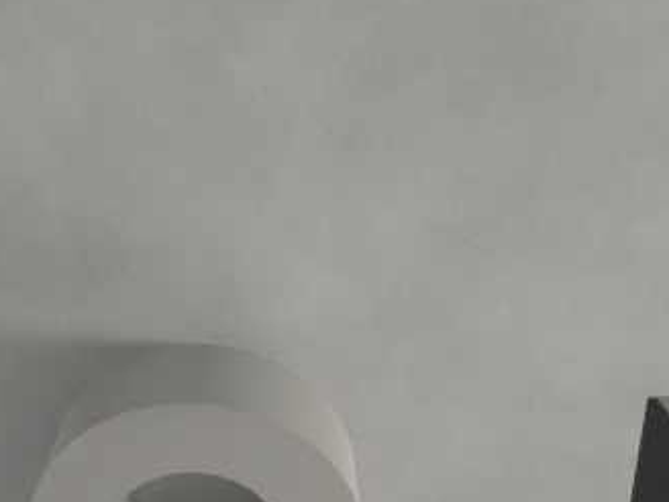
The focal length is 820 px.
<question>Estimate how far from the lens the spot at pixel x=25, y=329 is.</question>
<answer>about 15.1 centimeters</answer>
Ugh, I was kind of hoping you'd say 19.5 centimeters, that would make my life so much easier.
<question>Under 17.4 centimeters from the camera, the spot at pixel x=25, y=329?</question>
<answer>yep</answer>
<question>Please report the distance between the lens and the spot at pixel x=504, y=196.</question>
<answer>about 14.5 centimeters</answer>
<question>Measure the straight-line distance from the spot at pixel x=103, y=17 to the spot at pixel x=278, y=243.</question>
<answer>about 4.9 centimeters</answer>
